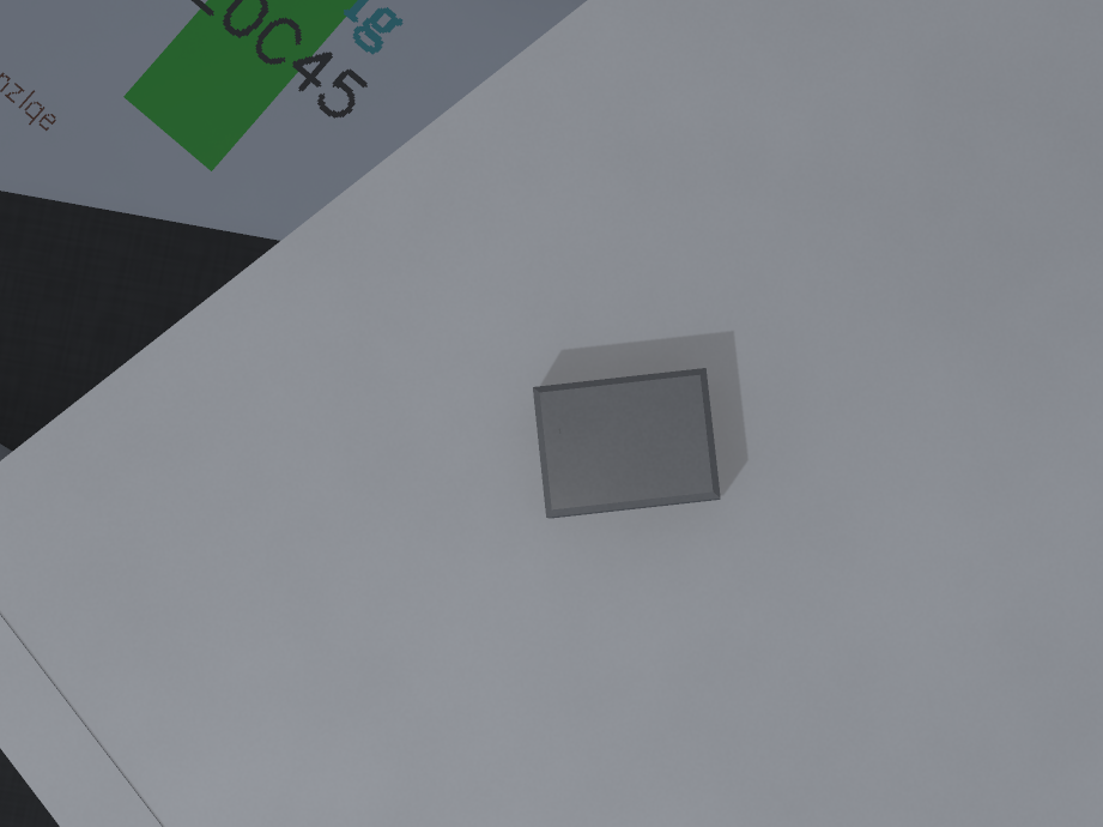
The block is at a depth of 19.3in.
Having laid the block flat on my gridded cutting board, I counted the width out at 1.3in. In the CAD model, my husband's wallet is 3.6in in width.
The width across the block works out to 1.3in.
